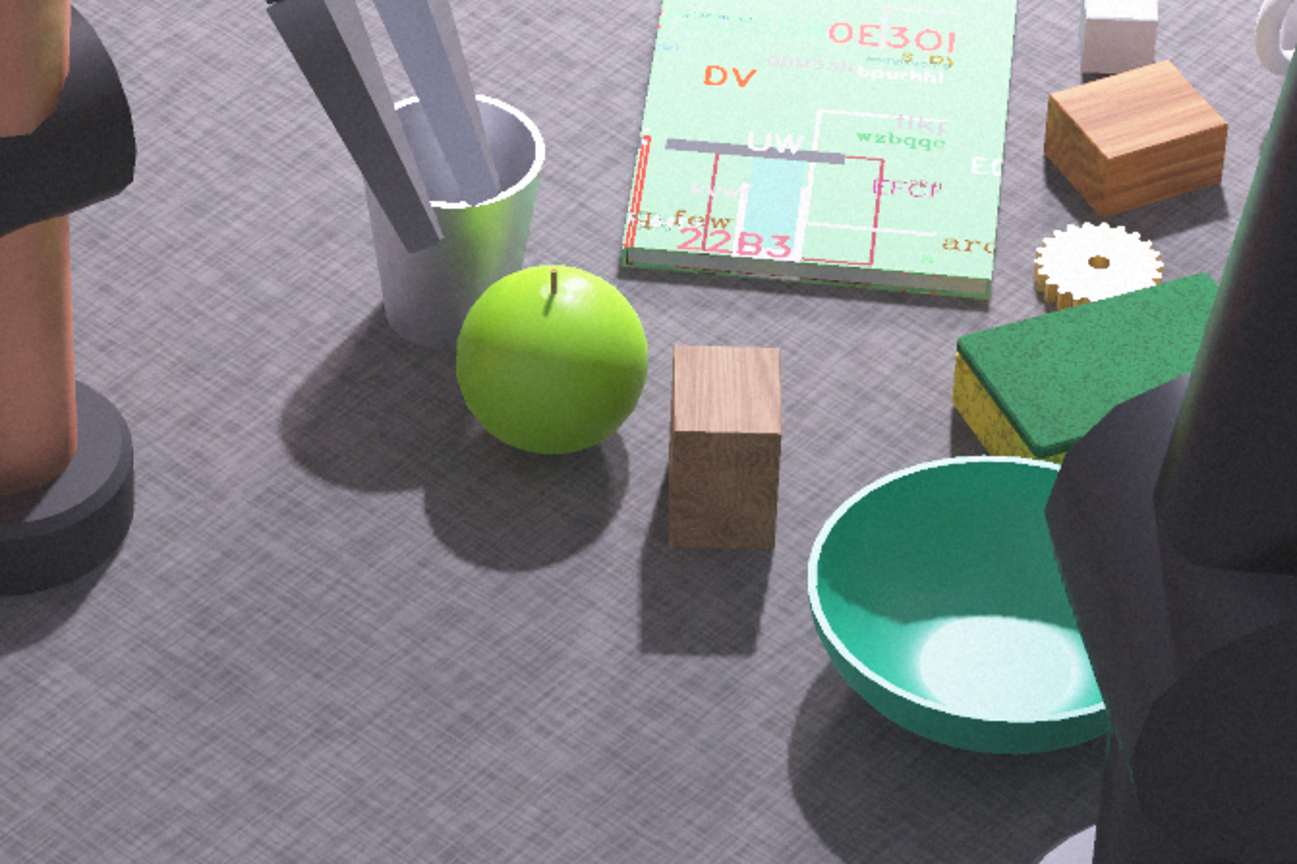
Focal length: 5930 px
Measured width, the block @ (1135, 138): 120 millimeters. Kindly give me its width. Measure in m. 0.12 m.
